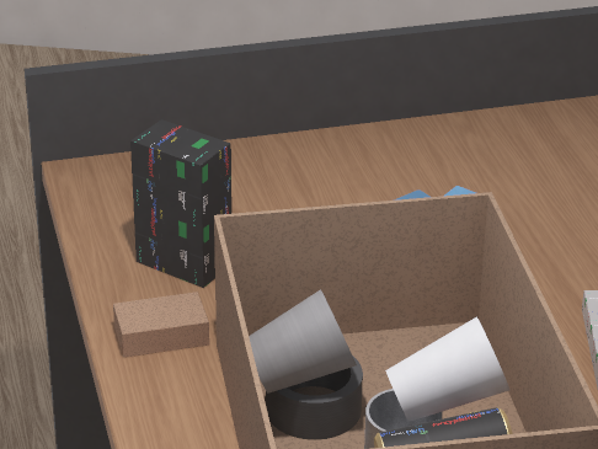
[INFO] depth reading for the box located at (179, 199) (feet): 6.5
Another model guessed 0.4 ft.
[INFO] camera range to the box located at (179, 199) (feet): 6.5
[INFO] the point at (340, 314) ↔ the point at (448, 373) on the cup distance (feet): 1
